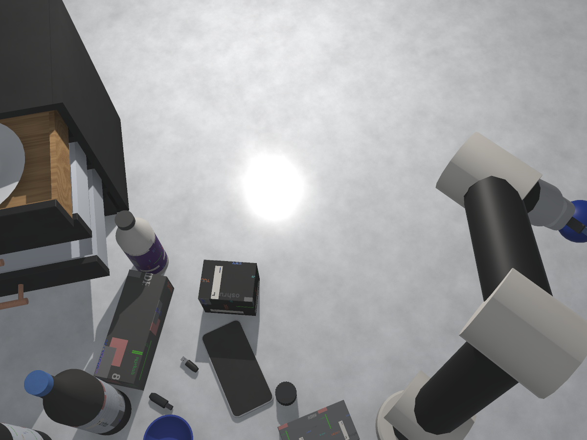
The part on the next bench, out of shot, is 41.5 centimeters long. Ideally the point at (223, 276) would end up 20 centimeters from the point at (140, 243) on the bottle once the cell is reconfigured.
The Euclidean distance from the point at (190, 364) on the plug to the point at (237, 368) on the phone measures 8.3 centimeters.
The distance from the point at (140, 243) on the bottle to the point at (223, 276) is 15 centimeters.
